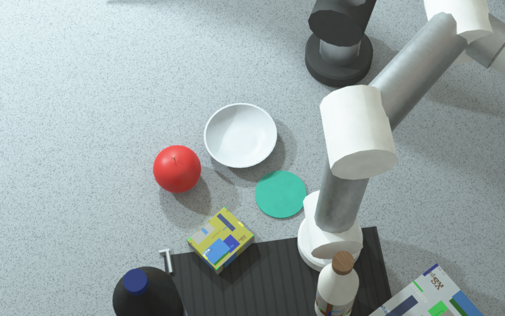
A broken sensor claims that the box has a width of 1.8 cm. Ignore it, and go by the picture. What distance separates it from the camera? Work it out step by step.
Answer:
Physical span ≈ 8.9 cm
Edge pixels: (201, 258), (240, 222)
Span in pixels = √((240 − 201)² + (258 − 222)²) = 53 px
Focal length ≈ 770 px
Depth = focal length × physical span ÷ span in pixels = 770 × 8.9 ÷ 53 = 129.3 cm
